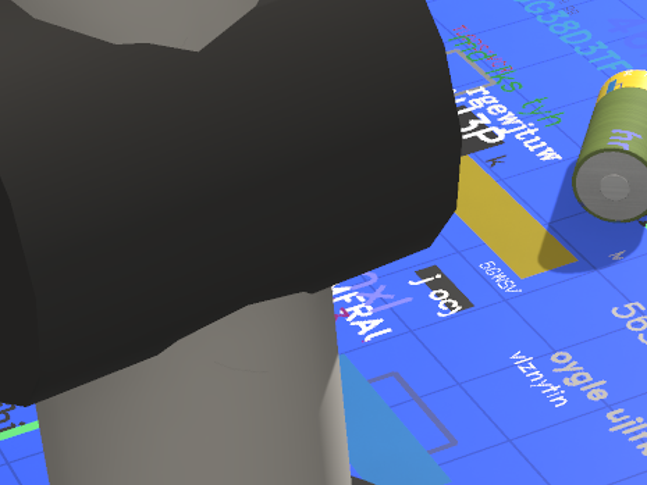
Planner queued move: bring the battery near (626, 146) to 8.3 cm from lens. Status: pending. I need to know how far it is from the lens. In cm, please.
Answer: 96.1
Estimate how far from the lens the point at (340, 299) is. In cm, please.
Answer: 95
